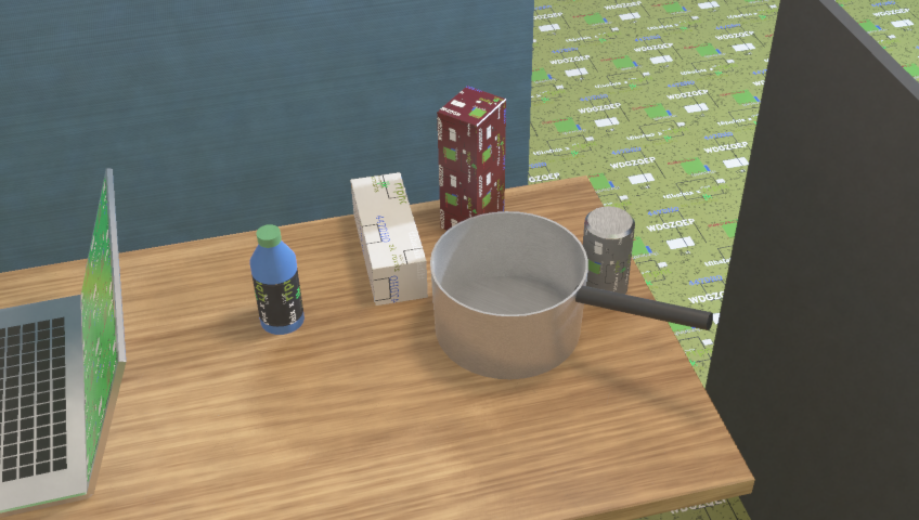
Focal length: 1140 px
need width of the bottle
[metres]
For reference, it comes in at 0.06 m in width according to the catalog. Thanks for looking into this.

0.06 m wide.

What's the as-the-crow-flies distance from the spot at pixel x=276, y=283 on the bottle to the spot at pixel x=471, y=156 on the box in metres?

I get 0.35 m.

